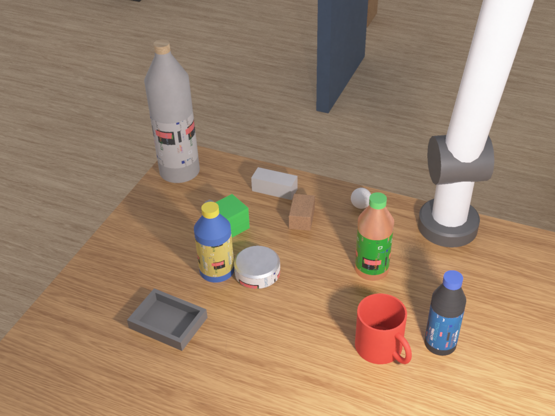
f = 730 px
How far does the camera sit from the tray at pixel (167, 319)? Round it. 130 cm
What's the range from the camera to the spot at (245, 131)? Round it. 288 cm
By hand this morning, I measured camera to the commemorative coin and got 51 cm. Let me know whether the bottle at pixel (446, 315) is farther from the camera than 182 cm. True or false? false
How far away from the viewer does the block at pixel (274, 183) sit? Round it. 152 cm
